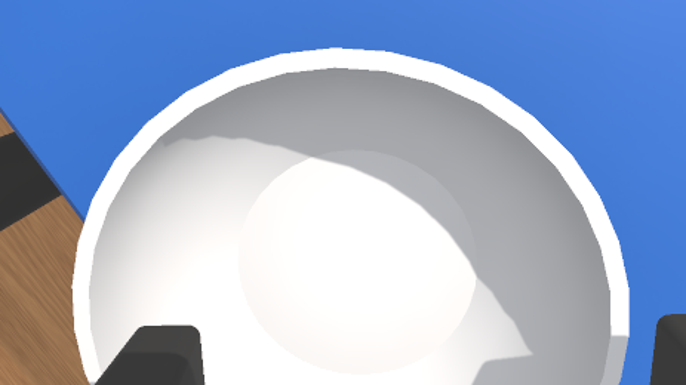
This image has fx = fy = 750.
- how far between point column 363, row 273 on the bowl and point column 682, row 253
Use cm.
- About 6.7cm.
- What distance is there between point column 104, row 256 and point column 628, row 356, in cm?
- About 11.3cm.
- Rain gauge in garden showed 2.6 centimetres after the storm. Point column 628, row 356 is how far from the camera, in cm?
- About 16.4cm.
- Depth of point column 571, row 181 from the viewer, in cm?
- About 11.9cm.
